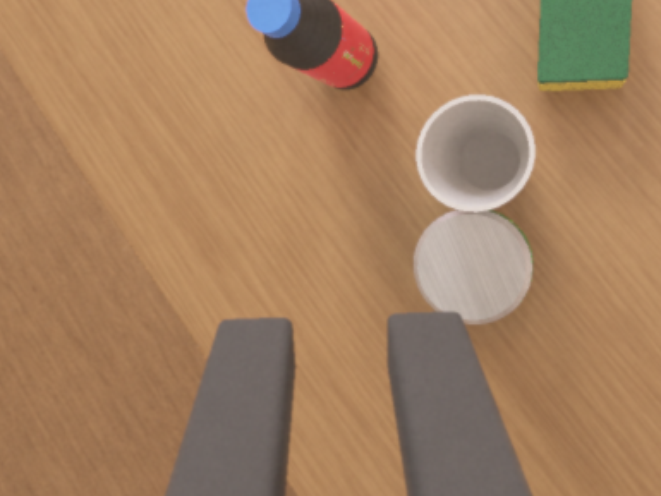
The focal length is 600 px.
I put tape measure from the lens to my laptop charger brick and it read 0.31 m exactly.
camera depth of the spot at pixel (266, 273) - 0.535 m
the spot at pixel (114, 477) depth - 1.713 m
